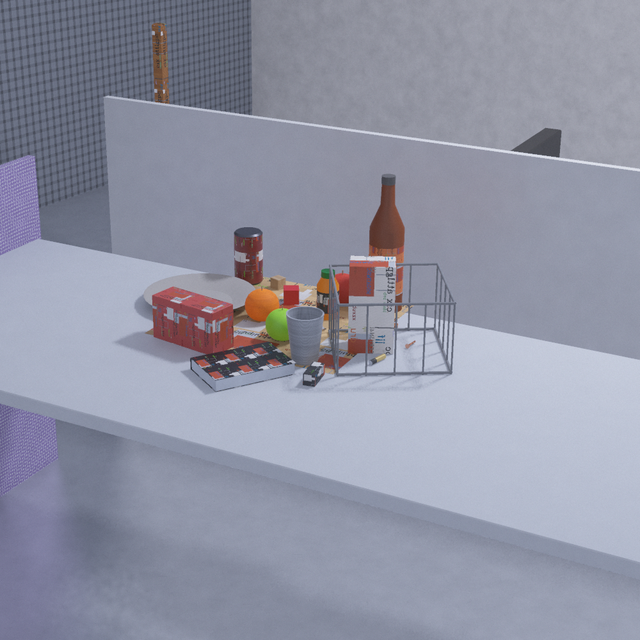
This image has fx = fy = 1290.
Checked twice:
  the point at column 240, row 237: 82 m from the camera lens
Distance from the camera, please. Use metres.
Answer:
82 m can't be right. It looks like about 2.93 m.
